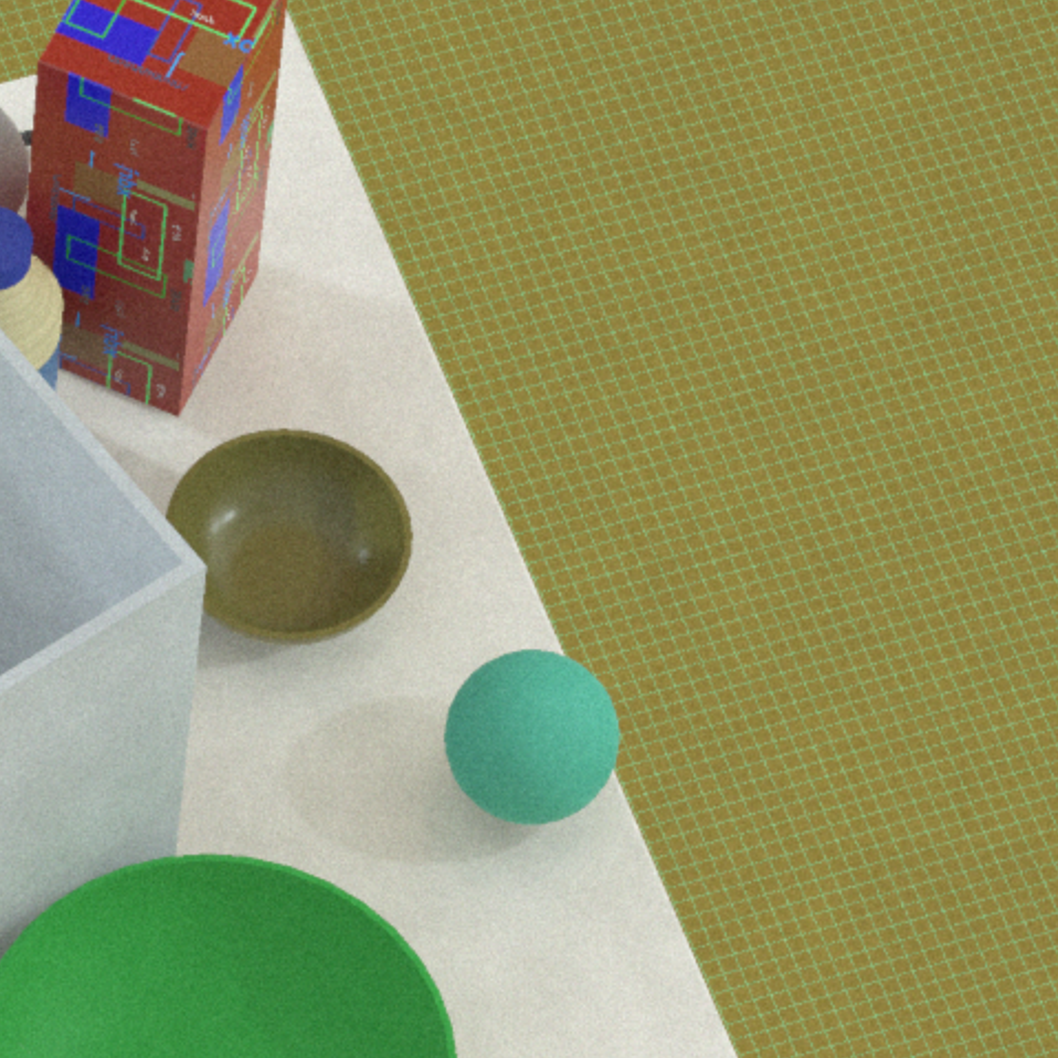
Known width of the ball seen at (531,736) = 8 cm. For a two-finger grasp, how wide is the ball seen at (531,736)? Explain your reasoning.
Real size ≈ 8.0 cm, as given
No estimate is needed, so the answer is 8.0 cm.
